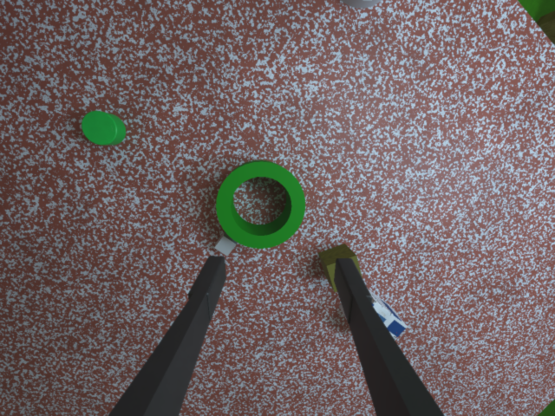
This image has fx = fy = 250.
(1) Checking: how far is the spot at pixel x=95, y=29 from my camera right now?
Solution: approximately 28.7 cm
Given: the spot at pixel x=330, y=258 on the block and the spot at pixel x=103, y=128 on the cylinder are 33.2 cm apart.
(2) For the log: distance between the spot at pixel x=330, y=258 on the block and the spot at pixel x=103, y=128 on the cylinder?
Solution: 33.2 cm
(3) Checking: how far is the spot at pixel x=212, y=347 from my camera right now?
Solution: approximately 40.1 cm
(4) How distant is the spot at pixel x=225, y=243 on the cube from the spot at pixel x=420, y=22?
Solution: approximately 38.8 cm
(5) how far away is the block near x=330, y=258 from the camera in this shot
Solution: approximately 35.3 cm
